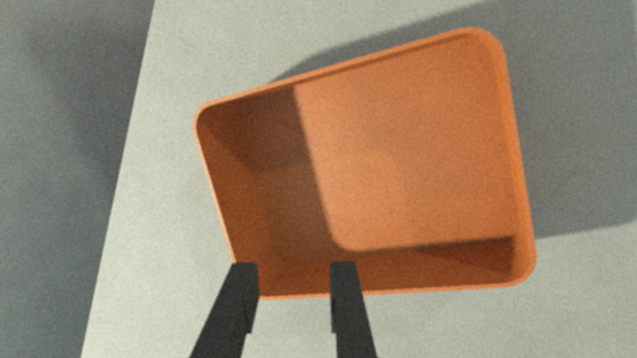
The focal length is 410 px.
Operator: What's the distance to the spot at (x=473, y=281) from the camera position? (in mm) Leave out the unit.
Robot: 194
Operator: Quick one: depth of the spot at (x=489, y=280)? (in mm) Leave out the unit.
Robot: 191
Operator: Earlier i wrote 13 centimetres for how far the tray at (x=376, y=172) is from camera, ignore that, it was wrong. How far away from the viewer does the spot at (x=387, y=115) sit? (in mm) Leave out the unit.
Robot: 227
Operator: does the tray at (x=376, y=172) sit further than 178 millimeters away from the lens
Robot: yes
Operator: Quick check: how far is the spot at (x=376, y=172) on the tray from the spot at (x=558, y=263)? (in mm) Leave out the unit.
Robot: 108
